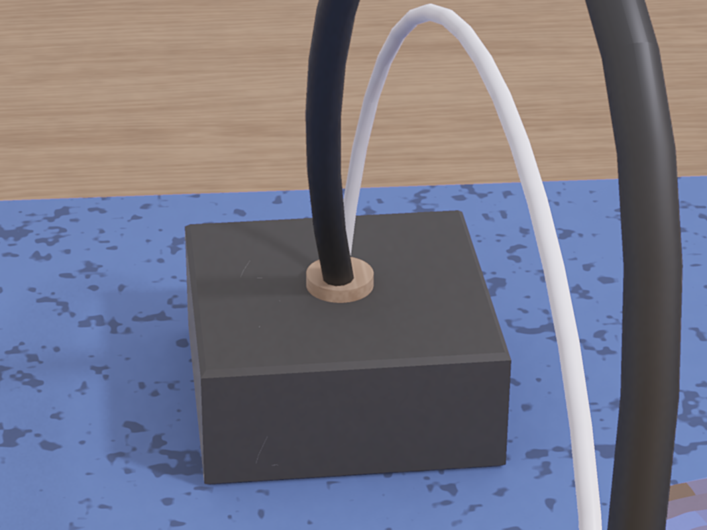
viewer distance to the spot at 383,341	29.4 inches
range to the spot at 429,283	30.8 inches
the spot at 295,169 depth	112.5 inches
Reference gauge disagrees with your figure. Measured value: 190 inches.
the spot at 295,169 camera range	190 inches
